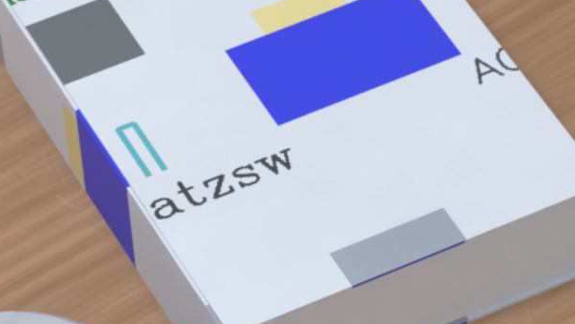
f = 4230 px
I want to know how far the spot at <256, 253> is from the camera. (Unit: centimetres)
about 118.7 centimetres

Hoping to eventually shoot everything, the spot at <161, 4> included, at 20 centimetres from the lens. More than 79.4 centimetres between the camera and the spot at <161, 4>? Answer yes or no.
yes

